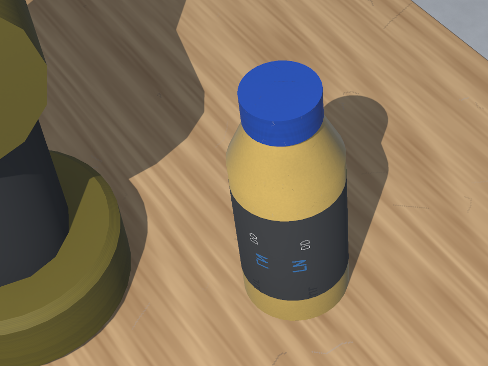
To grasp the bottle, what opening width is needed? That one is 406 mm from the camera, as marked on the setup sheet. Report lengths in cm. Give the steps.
Distance from the camera = 40.6 cm (from the question)
Edge pixels: (230, 192), (346, 188)
Span in pixels = √((346 − 230)² + (192 − 188)²) = 116 px
Focal length ≈ 1080 px
Actual span = distance from the camera × span in pixels / focal length = 40.6 × 116 / 1080 = 4.4 cm
